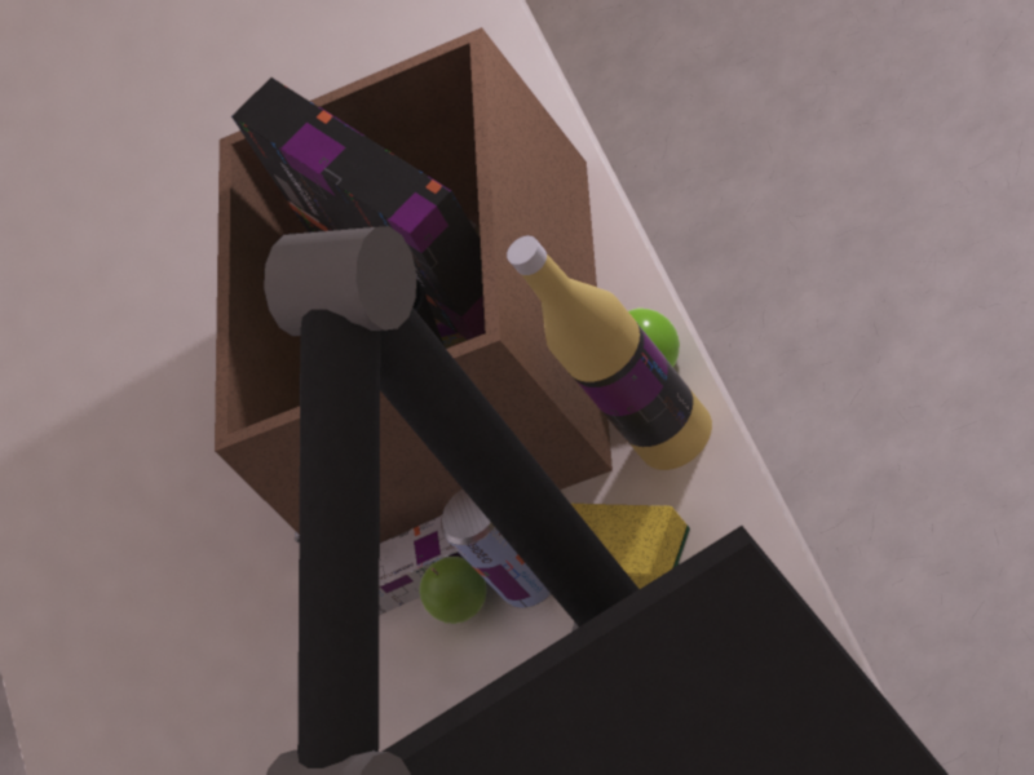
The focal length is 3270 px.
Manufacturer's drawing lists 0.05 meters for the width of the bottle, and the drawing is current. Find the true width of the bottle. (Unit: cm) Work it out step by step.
Actual size ≈ 5.0 cm (as stated)
Answer: 5.0 cm
